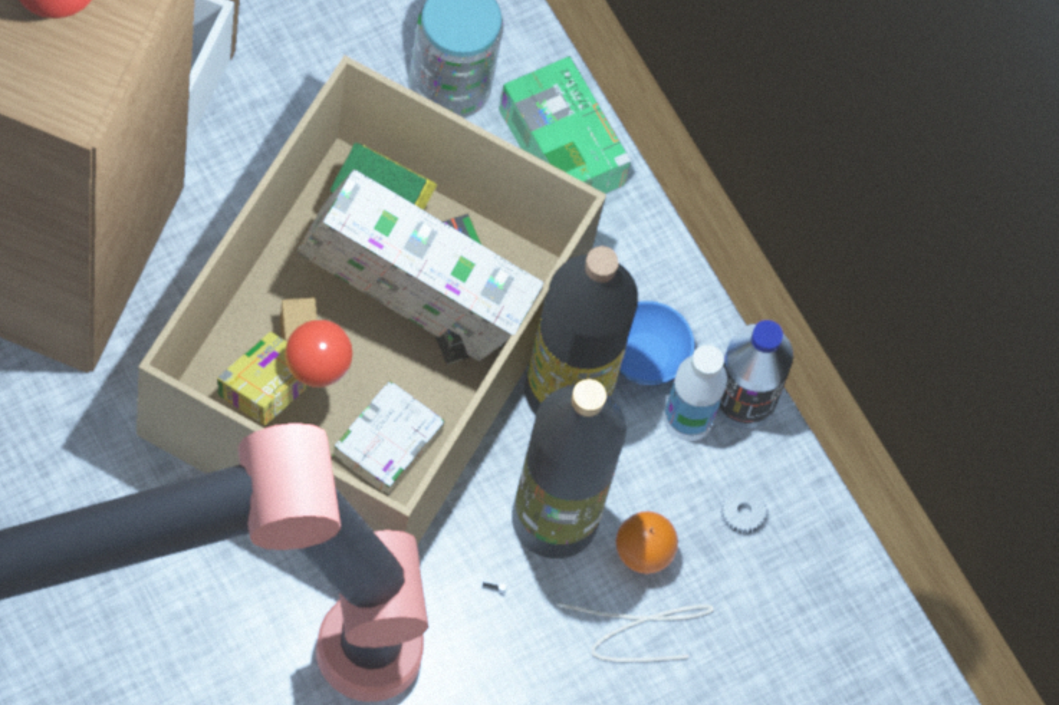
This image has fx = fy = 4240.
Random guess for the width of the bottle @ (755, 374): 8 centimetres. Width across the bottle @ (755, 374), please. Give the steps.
Distance ≈ 419.3 cm
Opposite edges: (723, 362), (783, 385)
Apparent size = √((783 − 723)² + (385 − 362)²) = 64 px
Actual size = distance × apparent size ÷ focal length = 419.3 × 64 ÷ 4240 = 6.3 cm
